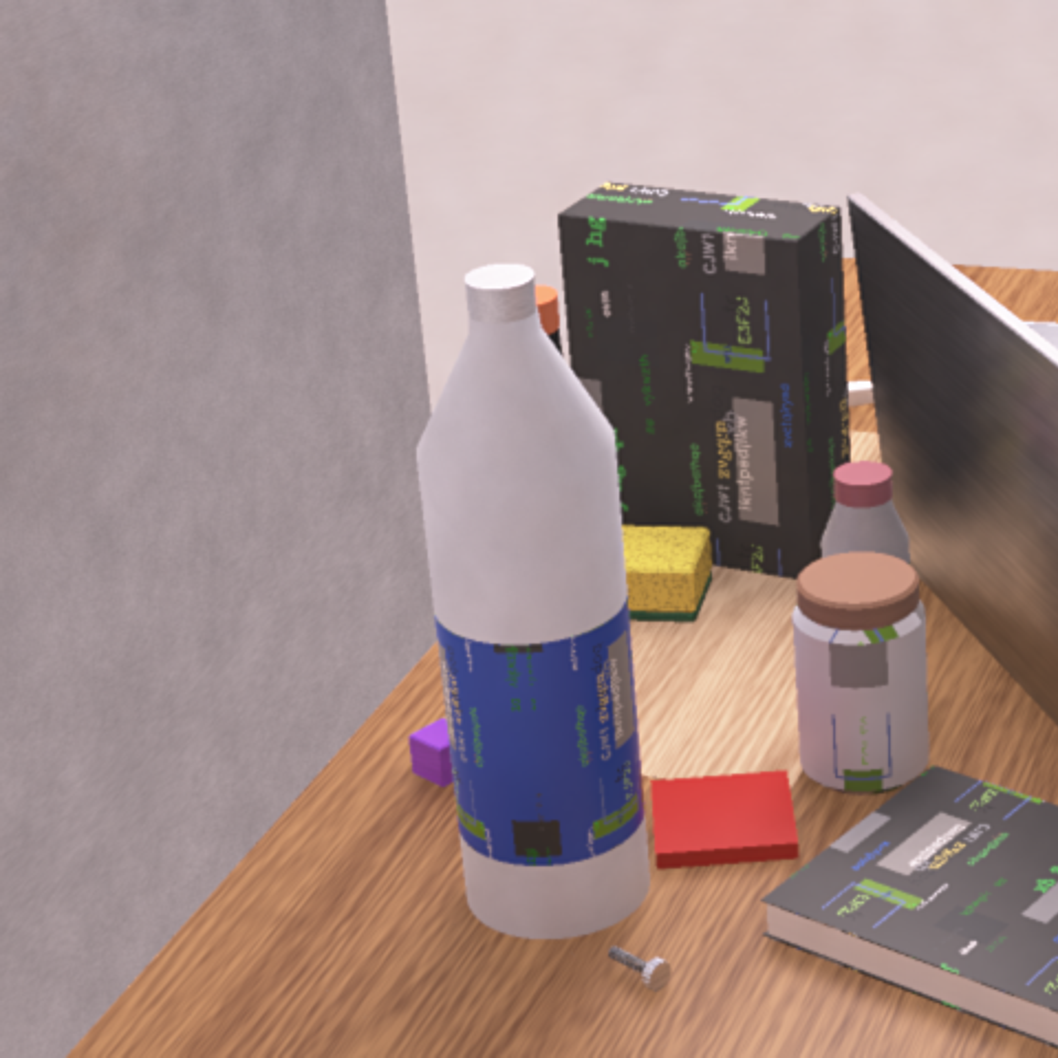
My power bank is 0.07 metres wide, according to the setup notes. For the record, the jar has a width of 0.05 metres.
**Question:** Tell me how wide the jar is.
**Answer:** 0.05 metres

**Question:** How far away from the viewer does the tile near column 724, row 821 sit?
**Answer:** 1.07 metres

